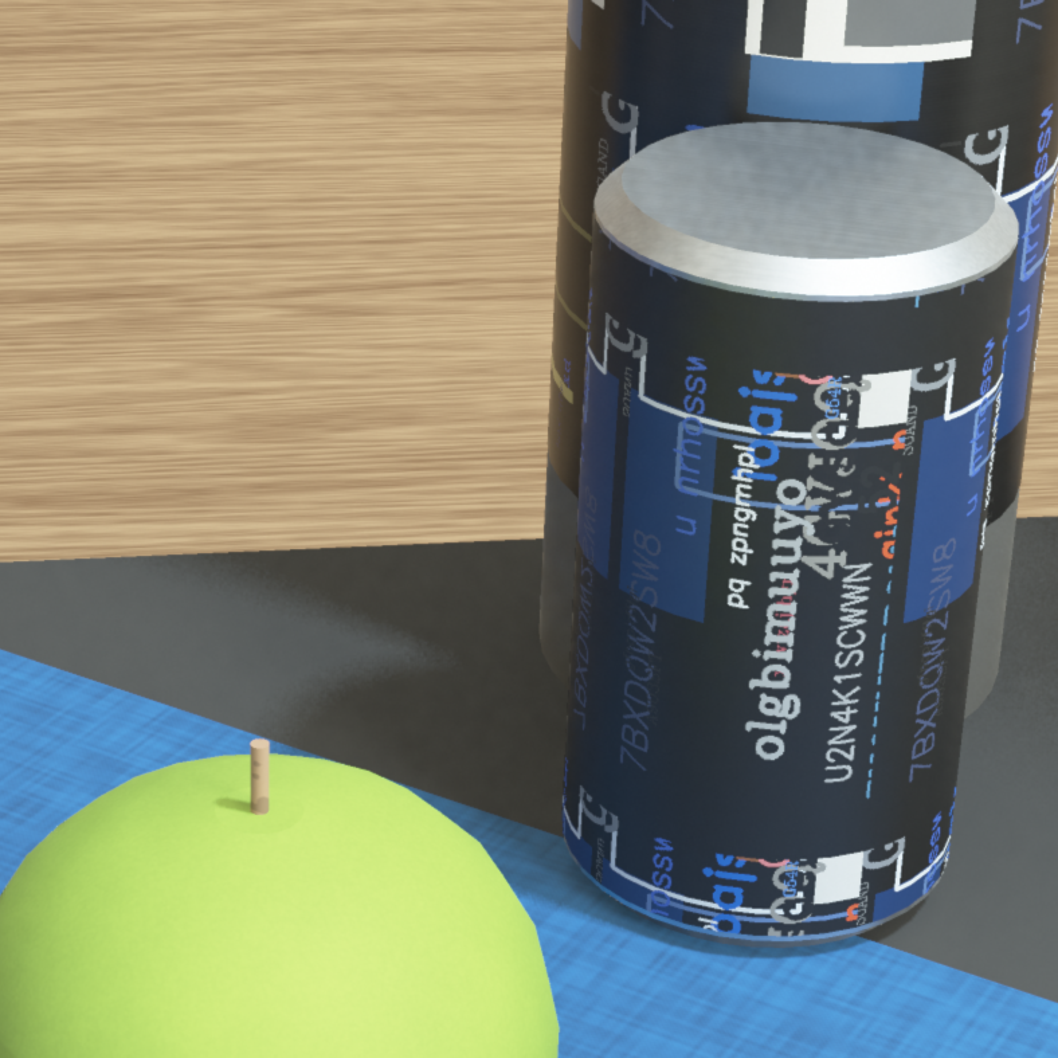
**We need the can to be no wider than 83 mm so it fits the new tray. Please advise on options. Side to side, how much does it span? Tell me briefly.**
The can: about 65 mm.

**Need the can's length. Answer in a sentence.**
It's about 133 mm long.

